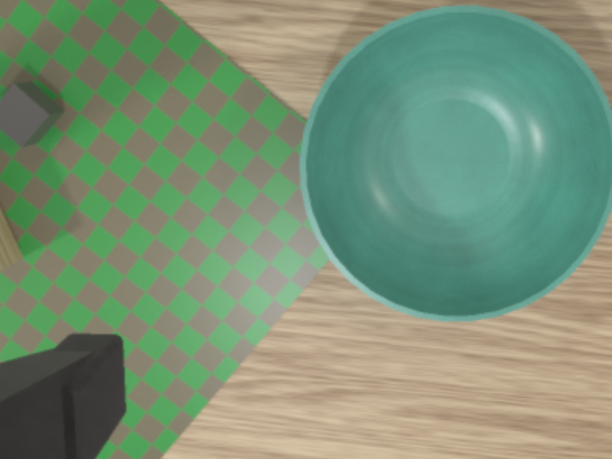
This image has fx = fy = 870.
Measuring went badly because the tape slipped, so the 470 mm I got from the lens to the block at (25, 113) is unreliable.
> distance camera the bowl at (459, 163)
454 mm
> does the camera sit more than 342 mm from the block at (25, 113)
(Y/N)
Y
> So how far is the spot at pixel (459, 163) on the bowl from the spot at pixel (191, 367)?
187 mm
